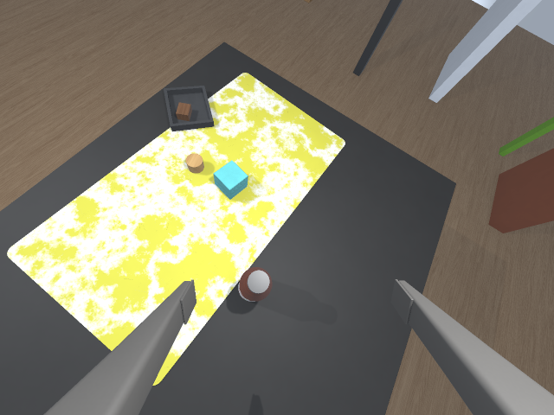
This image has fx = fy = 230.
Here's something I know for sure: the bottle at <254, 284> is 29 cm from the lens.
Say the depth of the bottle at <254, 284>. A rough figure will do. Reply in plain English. That's given as 29 cm.
